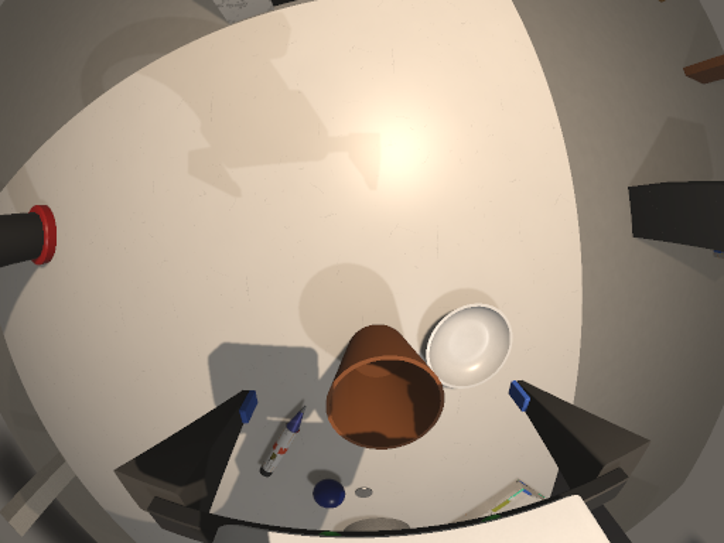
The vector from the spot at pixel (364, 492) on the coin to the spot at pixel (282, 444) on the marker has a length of 149 millimetres.
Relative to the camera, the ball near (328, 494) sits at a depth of 291 millimetres.
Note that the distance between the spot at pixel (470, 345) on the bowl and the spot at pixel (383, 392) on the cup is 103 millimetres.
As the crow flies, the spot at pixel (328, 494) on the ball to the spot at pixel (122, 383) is 321 millimetres.
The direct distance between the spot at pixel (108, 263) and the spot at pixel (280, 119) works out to 273 millimetres.
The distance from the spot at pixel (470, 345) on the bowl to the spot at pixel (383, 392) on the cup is 103 millimetres.
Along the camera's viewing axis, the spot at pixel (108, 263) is 270 millimetres out.
